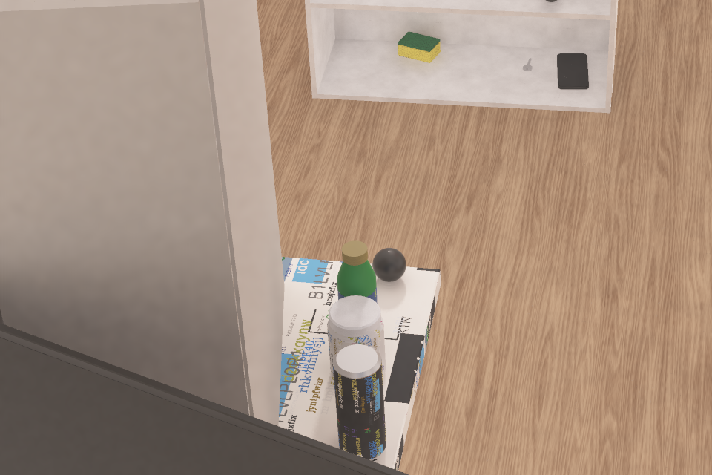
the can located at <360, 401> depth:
1.79 m.
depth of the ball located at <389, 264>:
2.06 m.
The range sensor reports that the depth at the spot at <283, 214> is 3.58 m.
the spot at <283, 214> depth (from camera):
3.58 m.
